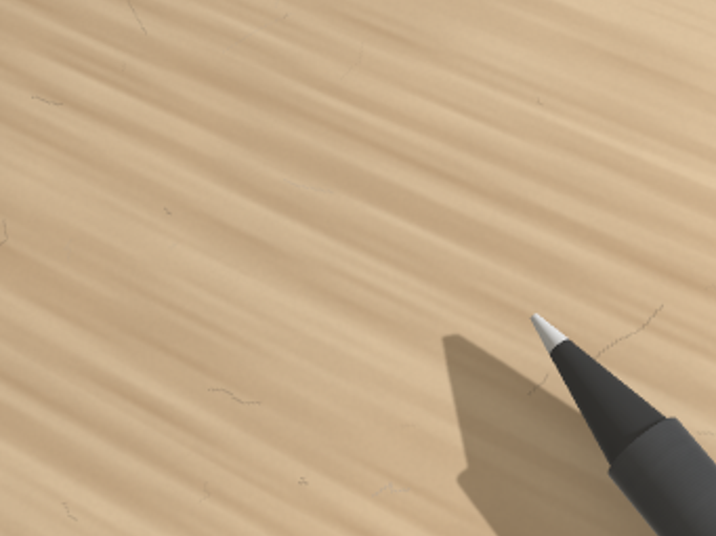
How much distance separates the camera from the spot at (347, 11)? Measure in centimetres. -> about 20.9 centimeters
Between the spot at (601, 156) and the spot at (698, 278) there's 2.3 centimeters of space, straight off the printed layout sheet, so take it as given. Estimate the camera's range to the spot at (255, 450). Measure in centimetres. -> about 17.9 centimeters
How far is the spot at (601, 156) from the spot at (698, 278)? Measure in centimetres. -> 2.3 centimeters
